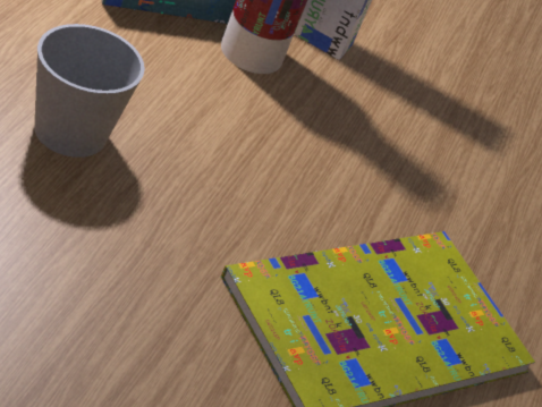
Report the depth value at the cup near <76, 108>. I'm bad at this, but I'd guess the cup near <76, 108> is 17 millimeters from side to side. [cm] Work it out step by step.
Physical size ≈ 7.3 cm
Endpoints: (37, 89), (133, 93)
Size in pixels = √((133 − 37)² + (93 − 89)²) = 96 px
Focal length ≈ 1310 px
Depth = focal length × physical size / size in pixels = 1310 × 7.3 / 96 = 99.6 cm
